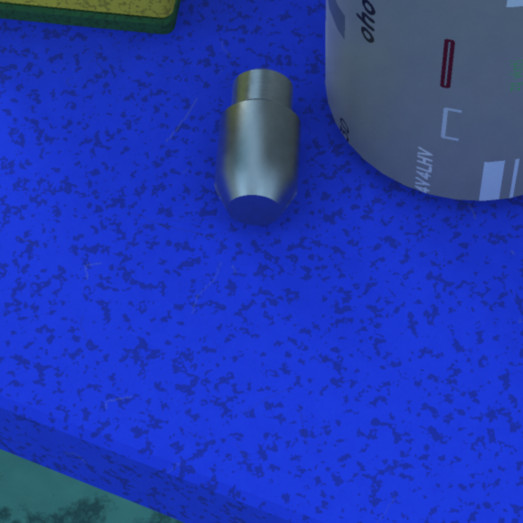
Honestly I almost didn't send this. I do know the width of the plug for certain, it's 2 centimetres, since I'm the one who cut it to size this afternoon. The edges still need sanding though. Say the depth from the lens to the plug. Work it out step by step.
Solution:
Real span = 2.0 cm (your figure)
Edges: (218, 144), (299, 148)
Span in the image = √((299 - 218)² + (148 - 144)²) = 81 px
Focal length ≈ 1730 px
Distance = focal length · real span / span in the image = 1730 · 2.0 / 81 = 42.7 cm
